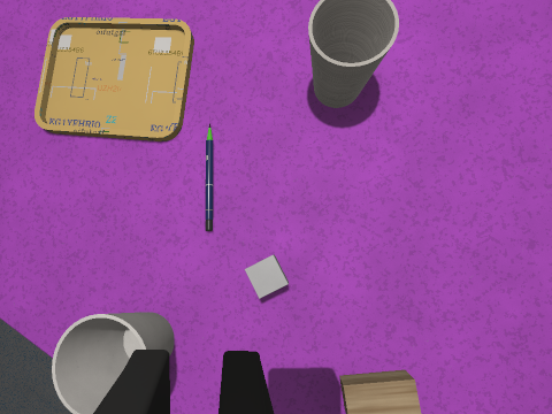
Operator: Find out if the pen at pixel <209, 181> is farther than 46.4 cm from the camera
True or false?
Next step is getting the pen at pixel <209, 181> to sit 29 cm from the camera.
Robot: False.
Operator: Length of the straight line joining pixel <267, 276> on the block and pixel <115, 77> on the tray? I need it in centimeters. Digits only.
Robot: 29.7
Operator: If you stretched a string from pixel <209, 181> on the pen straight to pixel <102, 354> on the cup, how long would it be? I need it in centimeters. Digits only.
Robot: 20.6
